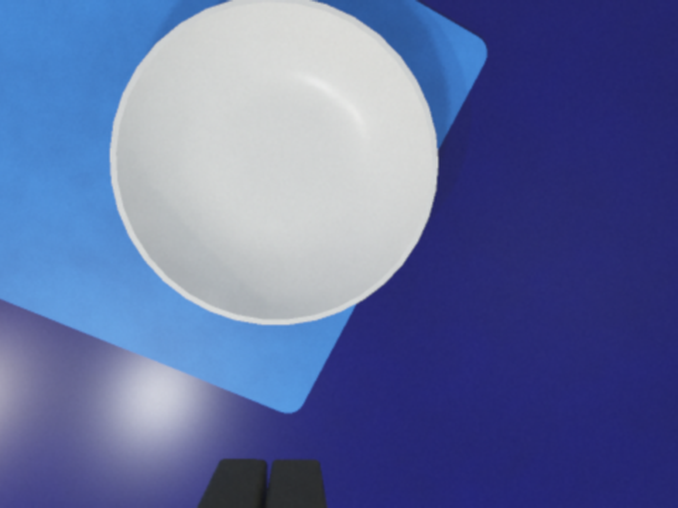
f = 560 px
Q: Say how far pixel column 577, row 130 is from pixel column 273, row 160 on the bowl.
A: 18.9 centimetres
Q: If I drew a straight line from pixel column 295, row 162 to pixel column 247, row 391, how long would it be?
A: 15.2 centimetres
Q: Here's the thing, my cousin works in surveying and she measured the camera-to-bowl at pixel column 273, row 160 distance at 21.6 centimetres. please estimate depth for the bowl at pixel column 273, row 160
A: 21.6 centimetres
